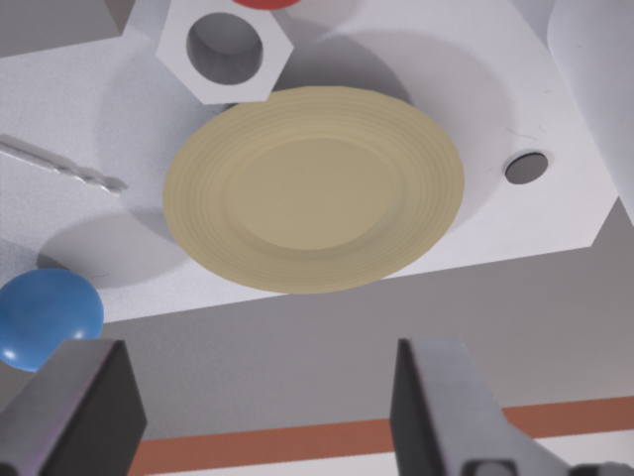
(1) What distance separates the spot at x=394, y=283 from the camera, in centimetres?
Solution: 30.1
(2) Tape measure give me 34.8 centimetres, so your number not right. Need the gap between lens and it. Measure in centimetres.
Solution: 34.8
